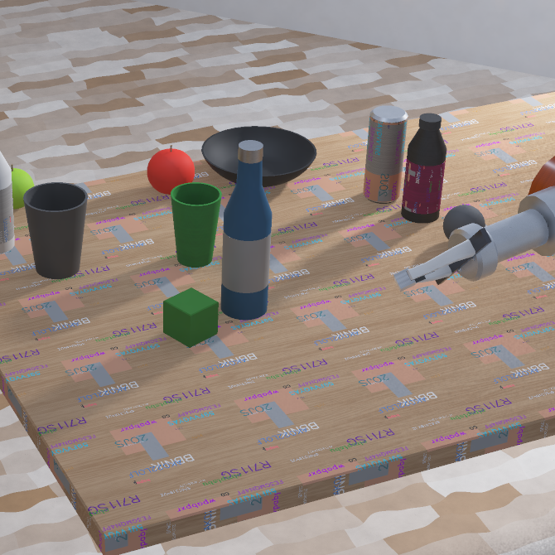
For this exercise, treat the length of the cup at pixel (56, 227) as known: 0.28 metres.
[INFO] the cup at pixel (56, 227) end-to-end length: 0.28 metres.
